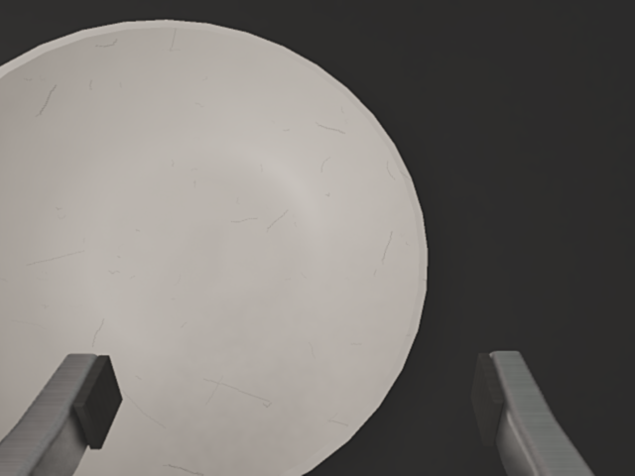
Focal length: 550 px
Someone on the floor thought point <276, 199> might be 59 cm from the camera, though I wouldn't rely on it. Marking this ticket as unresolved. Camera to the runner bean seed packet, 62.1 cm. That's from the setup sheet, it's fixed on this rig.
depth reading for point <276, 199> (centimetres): 22
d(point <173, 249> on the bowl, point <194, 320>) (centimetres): 2.8
